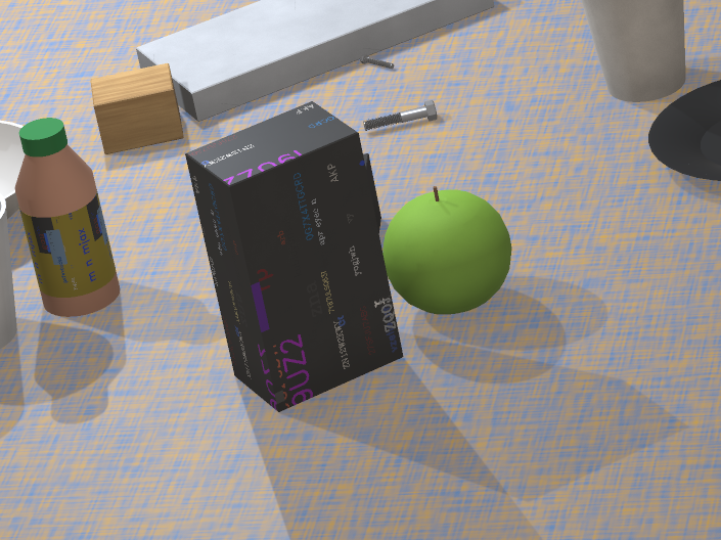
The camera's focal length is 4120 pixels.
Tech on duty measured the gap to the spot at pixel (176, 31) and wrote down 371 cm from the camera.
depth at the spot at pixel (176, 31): 371 cm.
